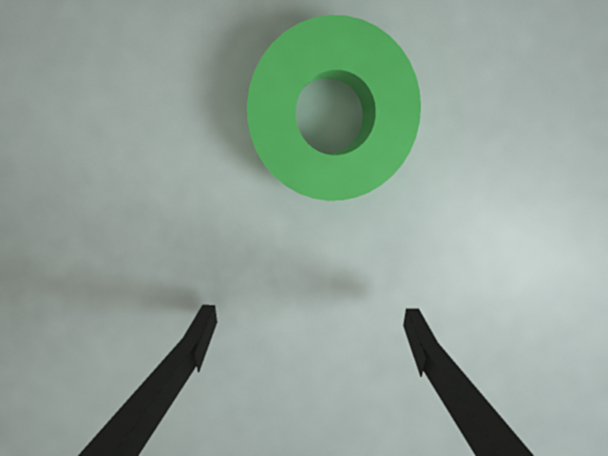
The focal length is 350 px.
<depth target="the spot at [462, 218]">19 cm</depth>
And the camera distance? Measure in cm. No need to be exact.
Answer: 19 cm
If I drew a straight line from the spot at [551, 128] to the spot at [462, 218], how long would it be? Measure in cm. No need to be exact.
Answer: 6 cm
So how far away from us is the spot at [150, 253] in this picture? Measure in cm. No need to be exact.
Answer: 18 cm
